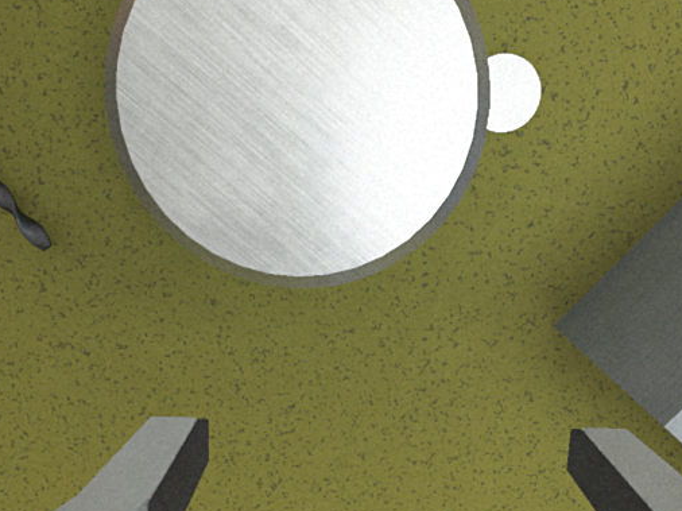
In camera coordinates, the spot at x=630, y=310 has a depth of 0.148 meters.
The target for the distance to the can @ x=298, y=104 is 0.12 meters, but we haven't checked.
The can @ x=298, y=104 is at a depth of 0.126 meters.
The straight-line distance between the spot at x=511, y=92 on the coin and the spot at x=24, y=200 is 0.138 meters.
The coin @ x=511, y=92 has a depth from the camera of 0.157 meters.
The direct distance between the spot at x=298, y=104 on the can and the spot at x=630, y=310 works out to 0.098 meters.
